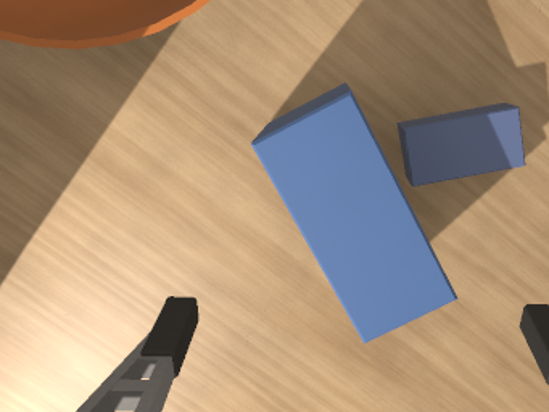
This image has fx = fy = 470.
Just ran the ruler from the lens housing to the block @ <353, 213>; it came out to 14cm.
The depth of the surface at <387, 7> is 16cm.
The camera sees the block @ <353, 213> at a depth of 14cm.
